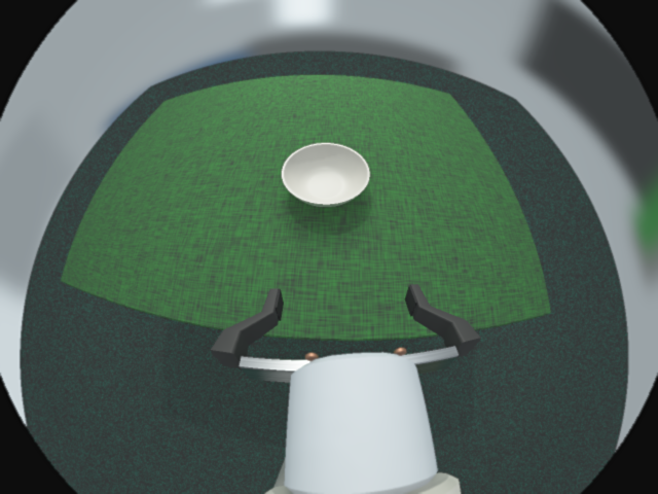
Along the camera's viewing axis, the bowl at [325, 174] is 0.368 m out.
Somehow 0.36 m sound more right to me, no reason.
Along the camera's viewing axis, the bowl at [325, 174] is 0.368 m out.
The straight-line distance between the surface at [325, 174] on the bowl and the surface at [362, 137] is 0.146 m.
